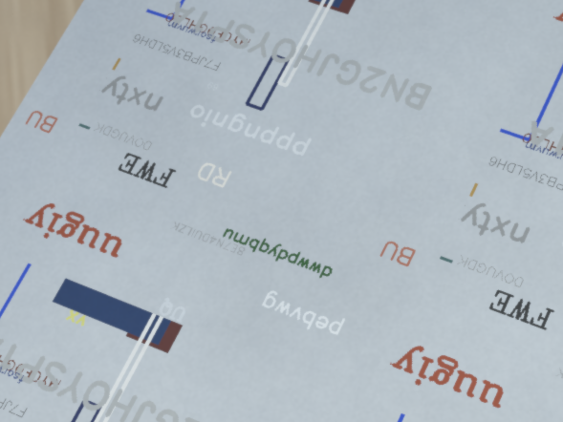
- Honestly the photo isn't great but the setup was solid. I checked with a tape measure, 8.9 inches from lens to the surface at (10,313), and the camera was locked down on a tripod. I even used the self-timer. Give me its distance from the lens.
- 8.9 inches.
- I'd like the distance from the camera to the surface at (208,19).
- ~9.6 inches.
